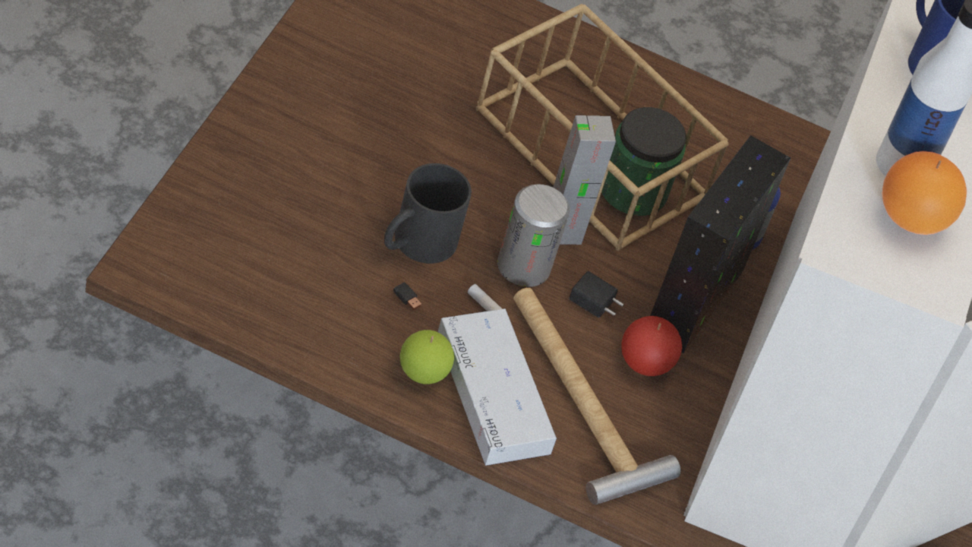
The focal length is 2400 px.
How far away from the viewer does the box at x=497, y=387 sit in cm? 275 cm
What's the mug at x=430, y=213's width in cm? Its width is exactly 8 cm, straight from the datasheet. 8 cm
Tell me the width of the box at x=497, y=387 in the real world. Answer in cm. 9 cm
